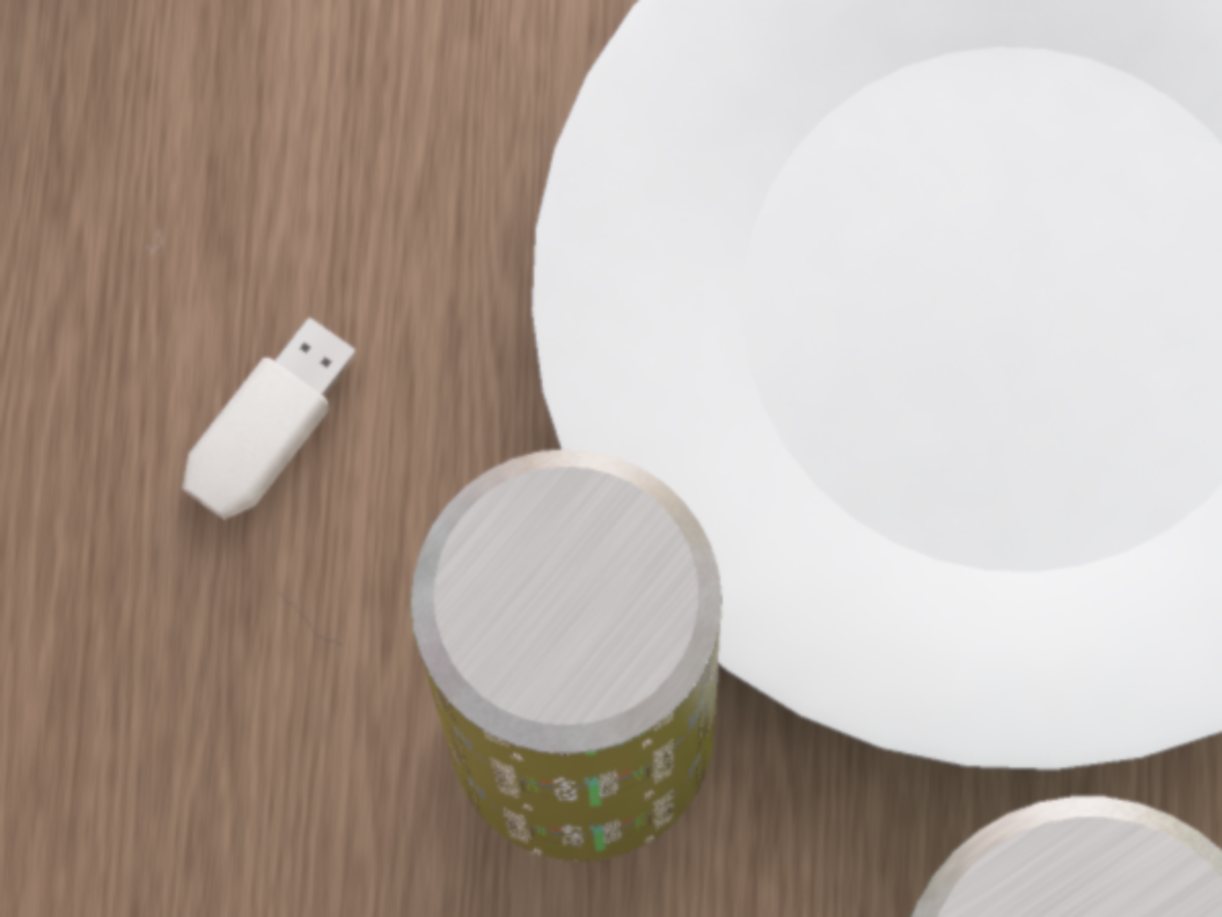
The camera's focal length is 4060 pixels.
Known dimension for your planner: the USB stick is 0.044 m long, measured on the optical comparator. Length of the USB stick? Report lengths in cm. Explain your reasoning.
Physical size = 4.4 cm (your figure)
No estimate is needed, so the answer is 4.4 cm.
